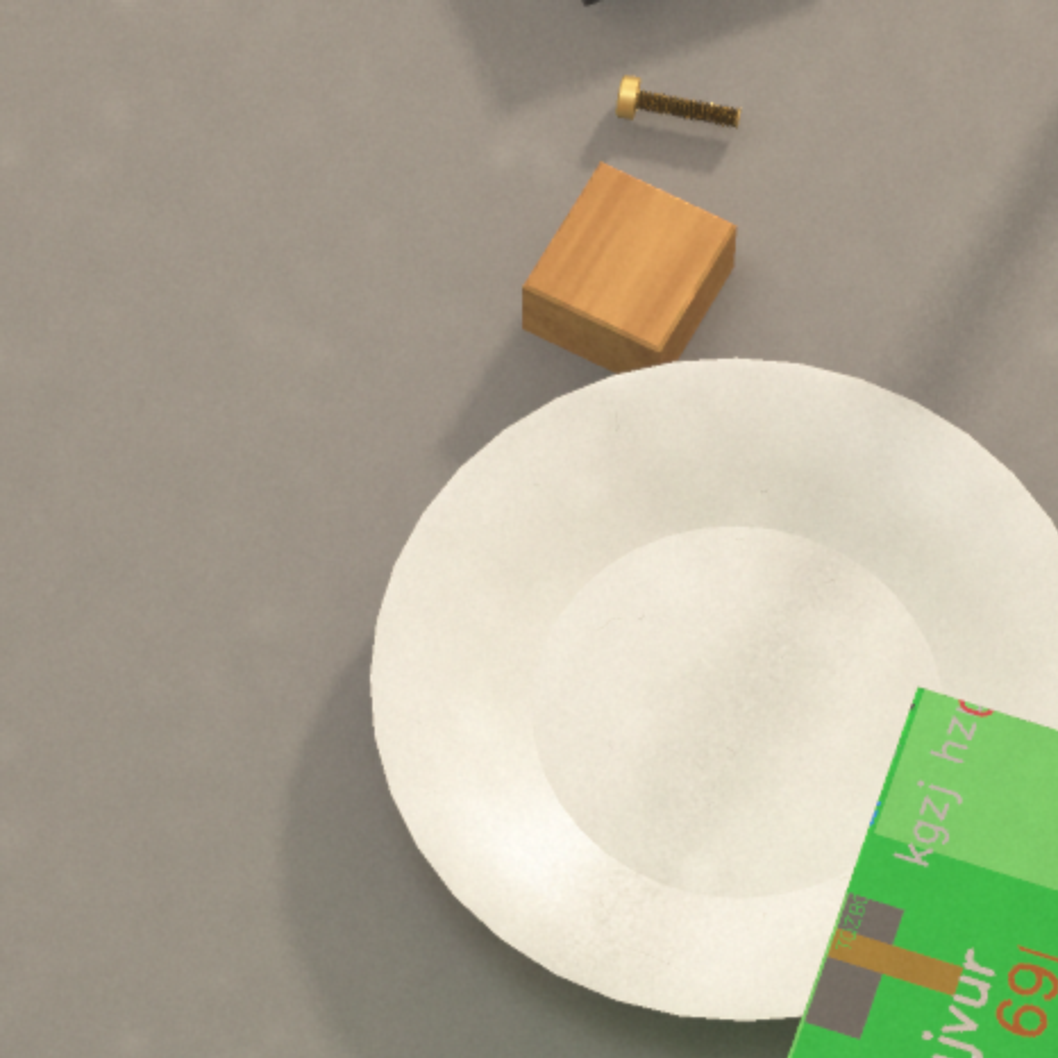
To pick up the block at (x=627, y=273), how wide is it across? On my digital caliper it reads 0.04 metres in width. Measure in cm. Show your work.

Actual span ≈ 4.0 cm (as stated)
So the width is 4.0 cm.
